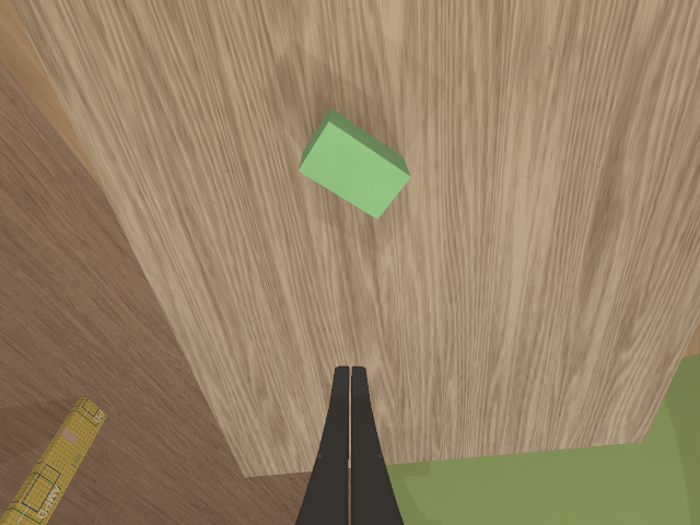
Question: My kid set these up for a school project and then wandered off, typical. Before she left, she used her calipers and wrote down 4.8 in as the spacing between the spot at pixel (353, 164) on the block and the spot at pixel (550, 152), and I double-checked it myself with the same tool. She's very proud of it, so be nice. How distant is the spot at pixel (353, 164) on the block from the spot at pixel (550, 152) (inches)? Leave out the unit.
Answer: 4.8

